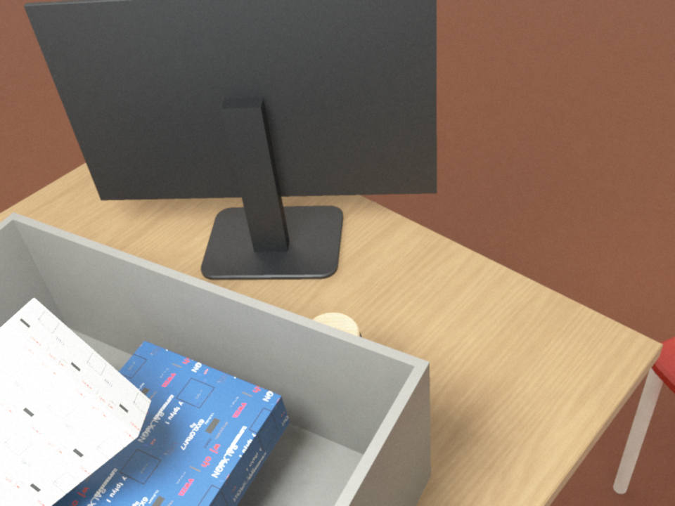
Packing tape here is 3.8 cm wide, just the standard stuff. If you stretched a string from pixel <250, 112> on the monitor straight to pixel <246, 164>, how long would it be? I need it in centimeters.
roughly 8.9 cm
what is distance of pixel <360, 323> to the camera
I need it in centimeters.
Looks like 109.5 cm.
